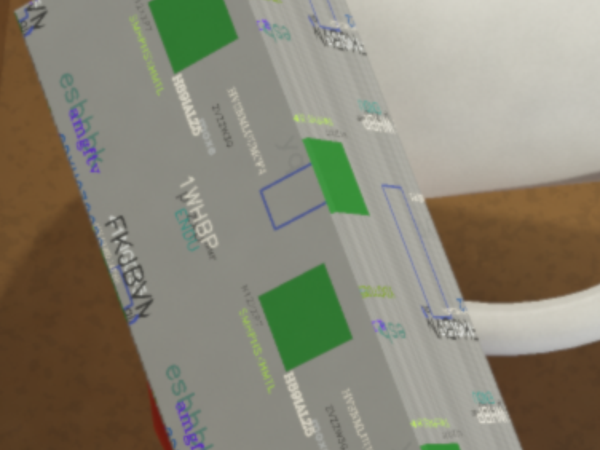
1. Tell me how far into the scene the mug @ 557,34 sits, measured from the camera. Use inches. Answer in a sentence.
The depth is 23.3 inches.
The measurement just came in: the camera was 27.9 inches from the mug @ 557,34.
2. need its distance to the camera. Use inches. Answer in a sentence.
It's 27.9 inches.
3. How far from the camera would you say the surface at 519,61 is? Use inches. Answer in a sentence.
It's 28 inches away.
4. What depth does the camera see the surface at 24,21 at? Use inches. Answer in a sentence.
That's 26.4 inches.
